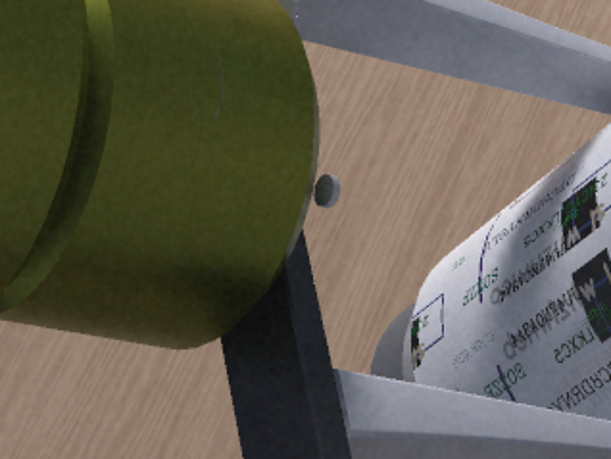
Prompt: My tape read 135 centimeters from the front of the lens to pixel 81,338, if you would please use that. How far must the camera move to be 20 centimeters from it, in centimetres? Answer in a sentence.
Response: That would be 115 centimeters.

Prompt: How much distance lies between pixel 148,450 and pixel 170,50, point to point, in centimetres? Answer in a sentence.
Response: I get 103.5 centimeters.

